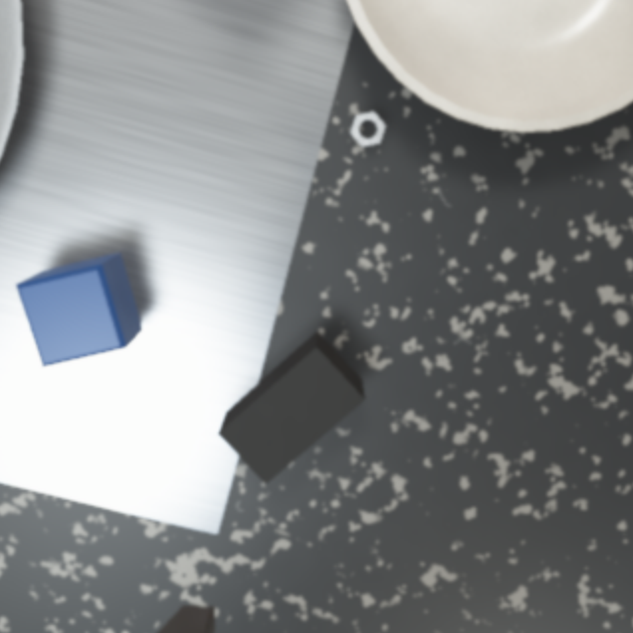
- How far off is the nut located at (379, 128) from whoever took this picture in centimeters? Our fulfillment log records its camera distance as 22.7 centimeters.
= 22.7
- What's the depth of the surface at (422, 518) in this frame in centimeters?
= 25.6
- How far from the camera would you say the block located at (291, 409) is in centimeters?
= 22.9
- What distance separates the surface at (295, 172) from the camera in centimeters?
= 23.4
